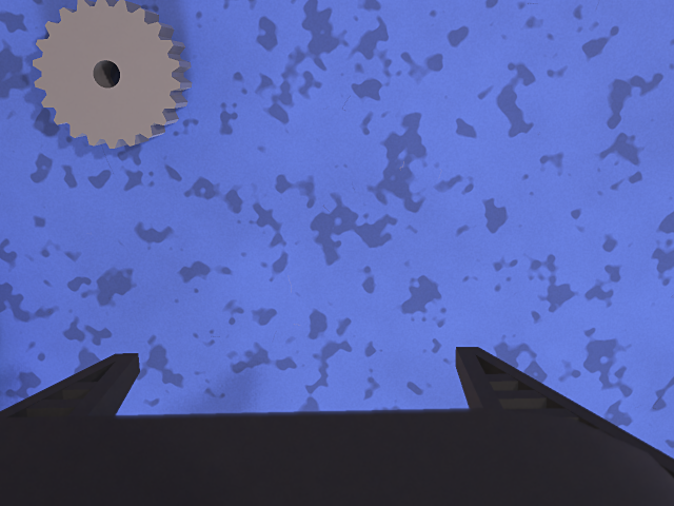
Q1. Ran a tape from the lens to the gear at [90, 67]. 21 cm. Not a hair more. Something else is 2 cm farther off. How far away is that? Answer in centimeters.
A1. 23

